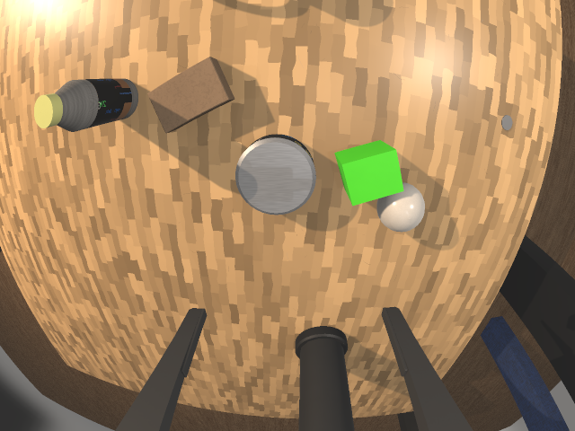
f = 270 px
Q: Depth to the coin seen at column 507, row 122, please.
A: Approximately 0.263 meters.
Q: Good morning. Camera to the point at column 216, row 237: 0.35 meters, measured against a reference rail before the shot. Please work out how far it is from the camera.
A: 0.35 meters.
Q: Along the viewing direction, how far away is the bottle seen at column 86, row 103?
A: Approximately 0.188 meters.
